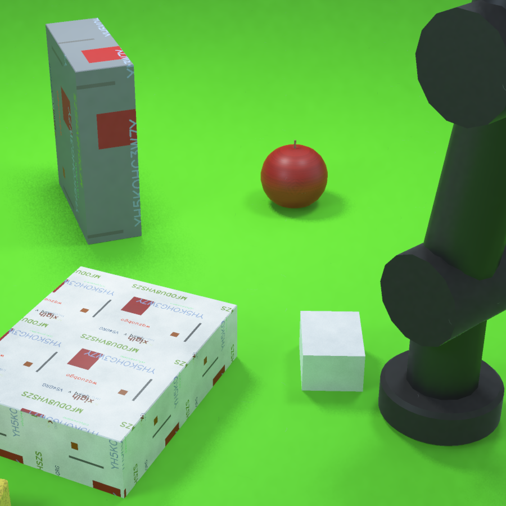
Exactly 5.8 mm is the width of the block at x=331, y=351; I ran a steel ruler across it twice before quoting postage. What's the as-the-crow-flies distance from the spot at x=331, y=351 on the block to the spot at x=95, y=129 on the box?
37.3 cm
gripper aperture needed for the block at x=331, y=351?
Roughly 5.8 cm. The 5.8 mm figure must have the wrong number or unit.
